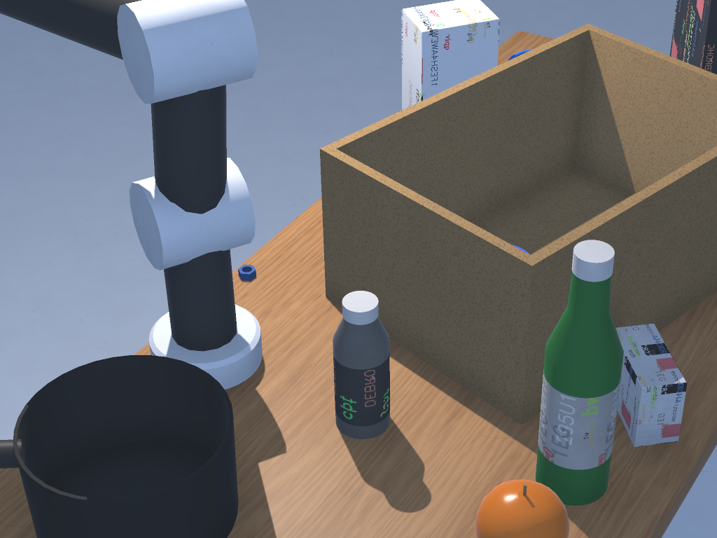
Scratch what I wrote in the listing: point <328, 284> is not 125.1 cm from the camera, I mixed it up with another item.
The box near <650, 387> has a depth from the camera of 113.3 cm.
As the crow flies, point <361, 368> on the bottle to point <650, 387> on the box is 24 cm.
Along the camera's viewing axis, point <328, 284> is 134.1 cm out.
